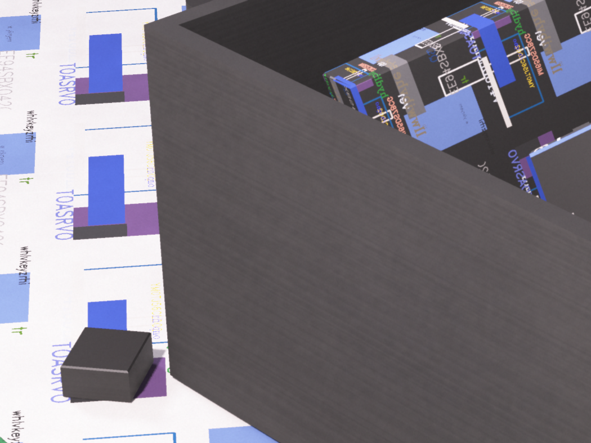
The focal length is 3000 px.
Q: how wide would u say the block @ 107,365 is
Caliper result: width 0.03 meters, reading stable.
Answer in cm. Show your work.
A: True span: about 3.0 cm (given)
So the width is 3.0 cm.
